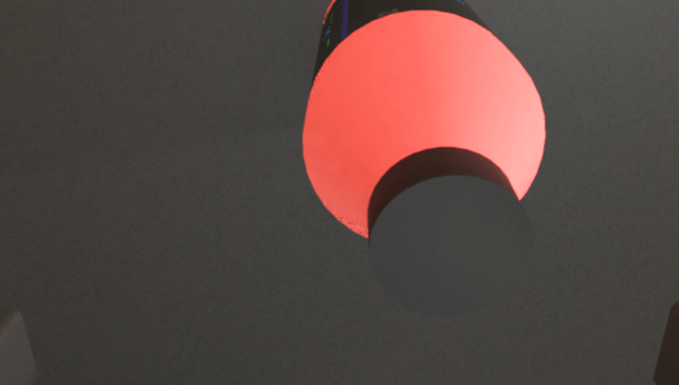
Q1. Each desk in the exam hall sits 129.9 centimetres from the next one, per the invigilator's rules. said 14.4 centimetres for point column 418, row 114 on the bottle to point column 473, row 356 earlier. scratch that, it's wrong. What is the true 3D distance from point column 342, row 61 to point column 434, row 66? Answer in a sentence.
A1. The distance is about 2.3 centimetres.

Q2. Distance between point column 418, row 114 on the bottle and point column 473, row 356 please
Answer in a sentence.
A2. That's roughly 23.5 centimetres.

